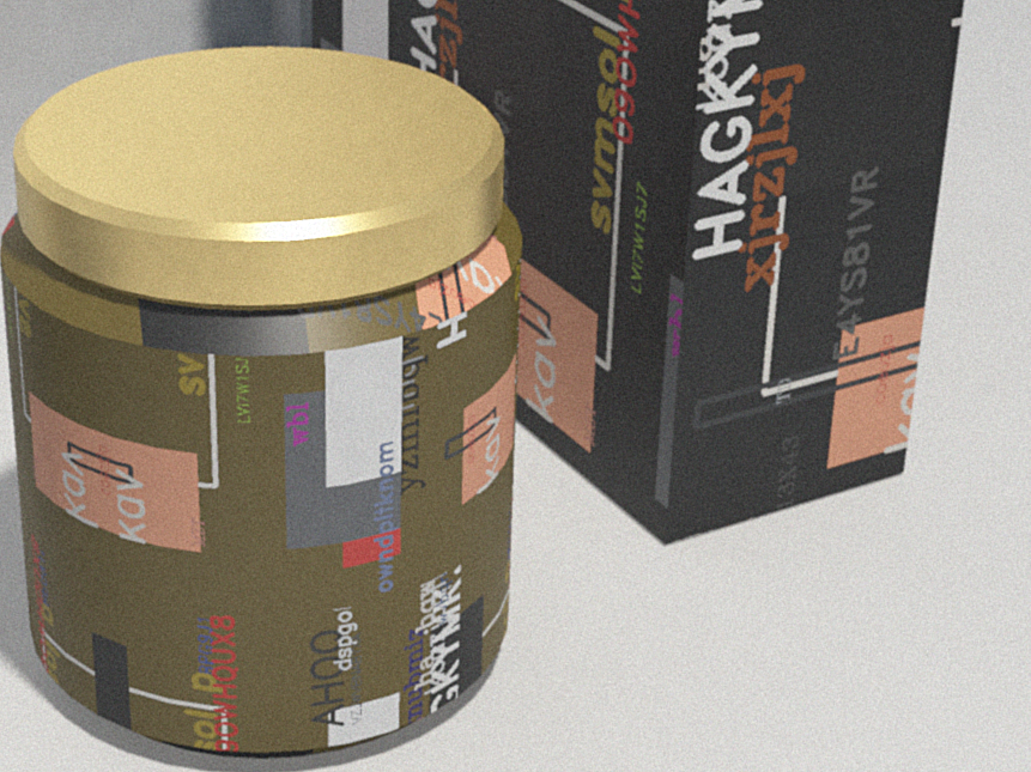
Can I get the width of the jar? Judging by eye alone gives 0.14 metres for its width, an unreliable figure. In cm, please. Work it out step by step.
Distance ≈ 39.5 cm
Endpoints: (12, 402), (515, 402)
Span in the image = 515 − 12 = 503 px
Focal length ≈ 2310 px
Physical span = distance × span in the image ÷ focal length = 39.5 × 503 ÷ 2310 = 8.6 cm
